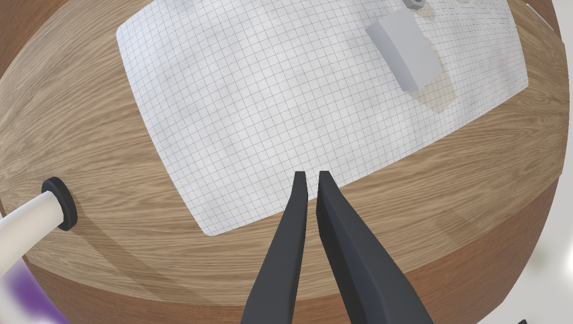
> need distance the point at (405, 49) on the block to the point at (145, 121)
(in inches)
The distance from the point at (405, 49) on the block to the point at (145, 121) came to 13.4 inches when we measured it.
13.4
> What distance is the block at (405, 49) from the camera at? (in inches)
7.7
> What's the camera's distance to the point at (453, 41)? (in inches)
8.9
